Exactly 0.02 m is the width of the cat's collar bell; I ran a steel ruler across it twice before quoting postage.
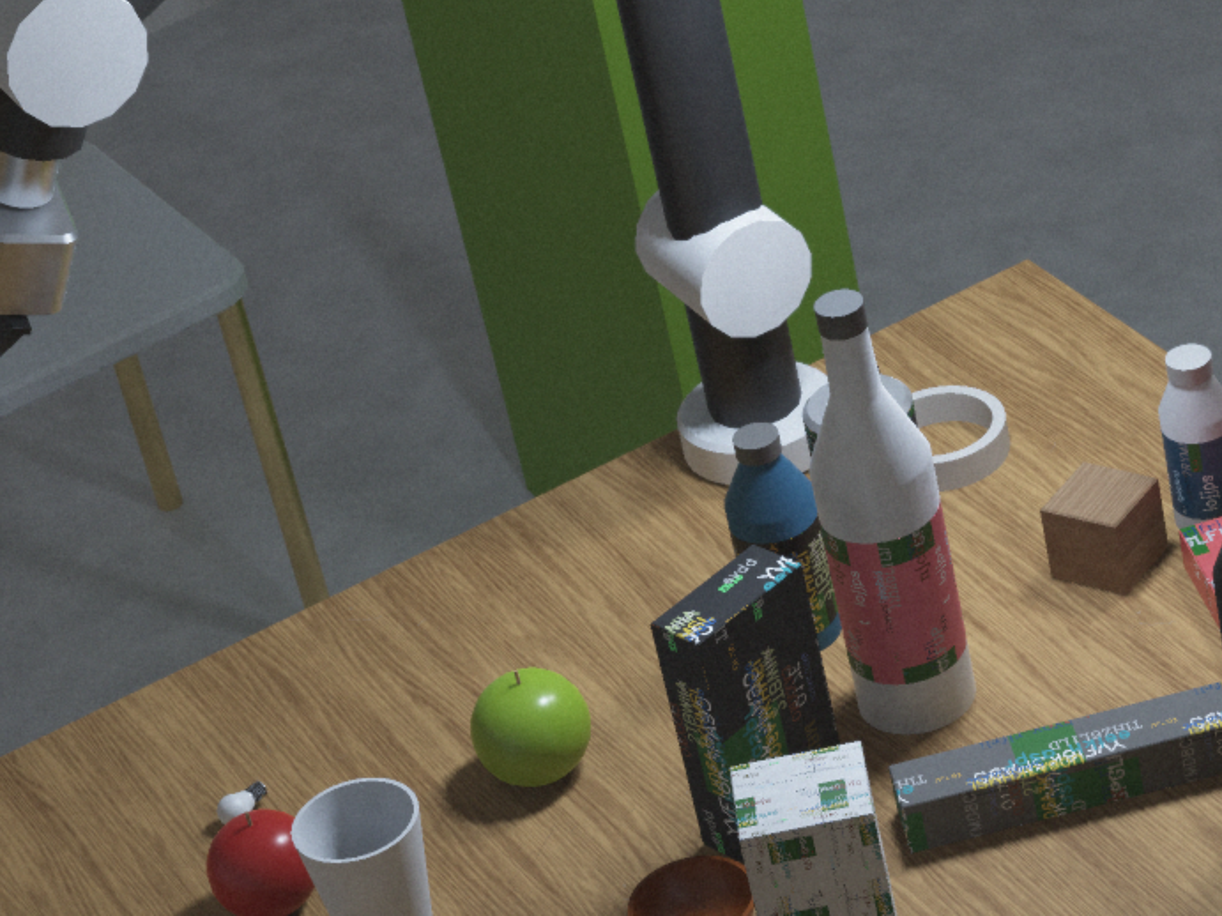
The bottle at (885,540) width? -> 0.07 m
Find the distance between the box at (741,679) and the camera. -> 2.41 m
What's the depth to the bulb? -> 2.58 m
